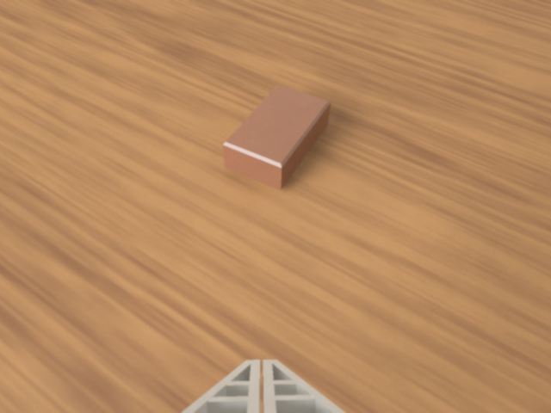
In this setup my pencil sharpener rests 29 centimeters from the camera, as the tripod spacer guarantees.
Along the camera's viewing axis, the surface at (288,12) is 39.2 centimeters out.
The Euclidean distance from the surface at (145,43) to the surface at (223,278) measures 22.7 centimeters.
